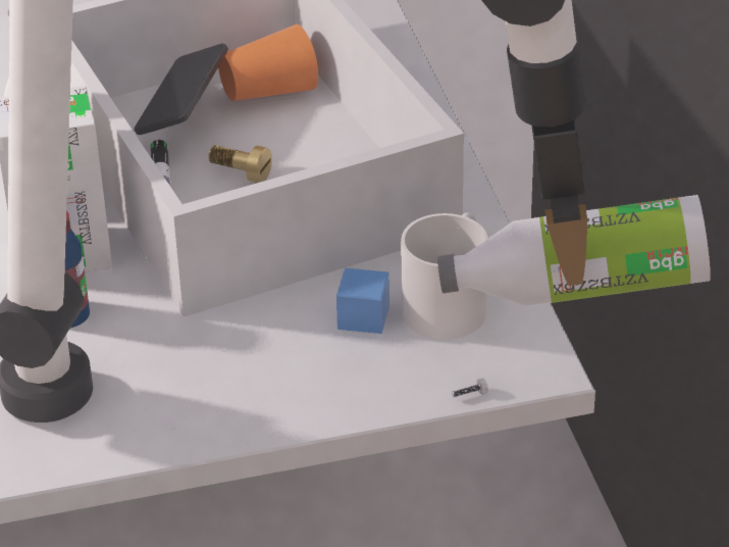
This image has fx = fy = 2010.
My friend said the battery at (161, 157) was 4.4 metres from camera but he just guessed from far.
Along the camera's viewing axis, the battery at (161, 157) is 2.1 metres out.
